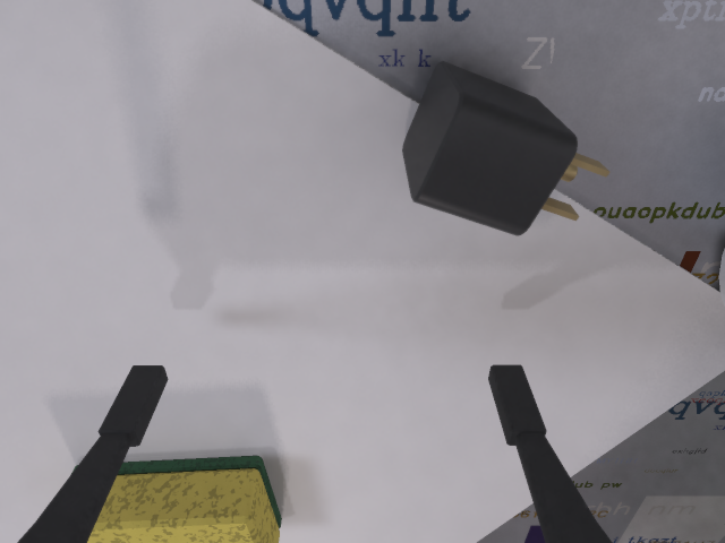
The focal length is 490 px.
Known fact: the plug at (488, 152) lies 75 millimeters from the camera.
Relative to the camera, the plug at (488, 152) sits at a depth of 75 millimeters.
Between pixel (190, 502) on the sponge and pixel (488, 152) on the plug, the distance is 139 millimeters.
